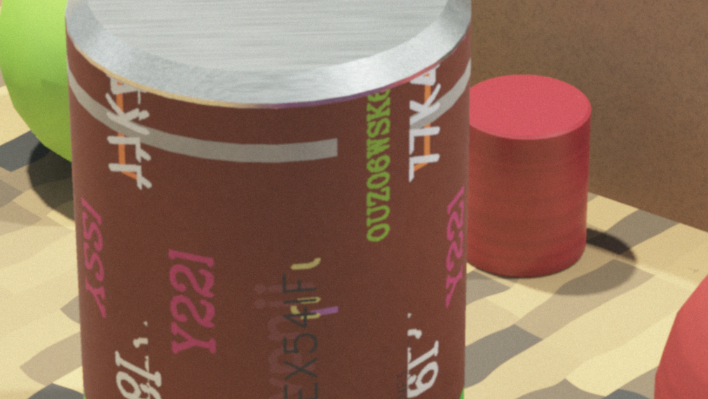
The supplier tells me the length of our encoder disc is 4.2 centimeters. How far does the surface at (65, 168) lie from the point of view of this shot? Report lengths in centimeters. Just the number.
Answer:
77.7
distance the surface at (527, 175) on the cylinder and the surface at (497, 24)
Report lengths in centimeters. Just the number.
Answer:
5.4
